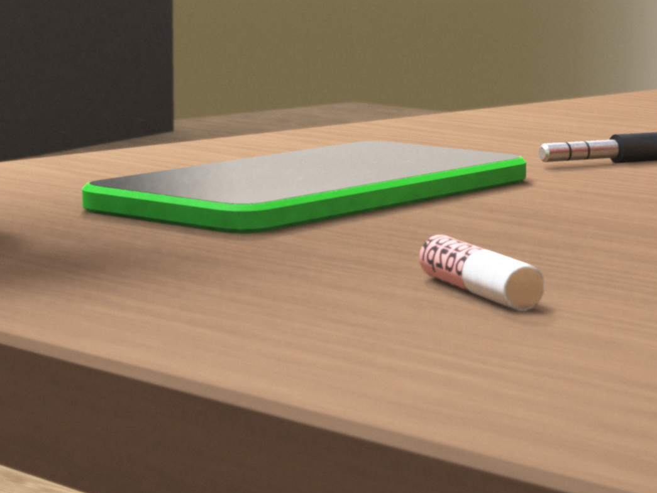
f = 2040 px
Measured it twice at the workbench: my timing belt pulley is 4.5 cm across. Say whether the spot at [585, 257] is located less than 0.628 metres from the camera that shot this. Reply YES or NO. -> YES.
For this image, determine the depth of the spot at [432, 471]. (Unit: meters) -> ~0.348 metres.
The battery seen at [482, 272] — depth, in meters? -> ~0.466 metres.
